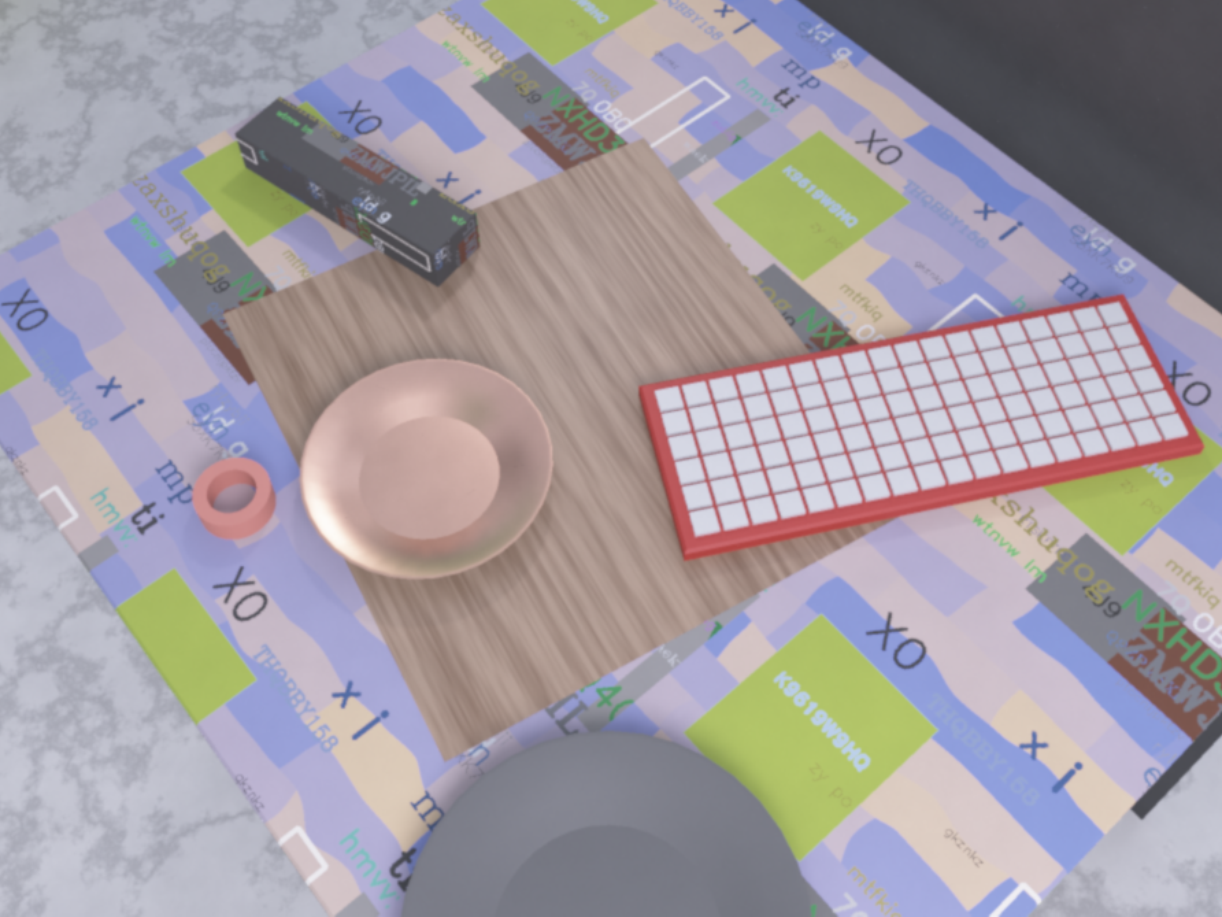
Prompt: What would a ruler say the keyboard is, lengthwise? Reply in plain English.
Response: Around 35.5 cm long.

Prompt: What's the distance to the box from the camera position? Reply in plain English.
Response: The depth is 106.5 cm.

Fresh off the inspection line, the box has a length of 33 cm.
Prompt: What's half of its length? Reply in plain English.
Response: It works out to 16.5 cm.

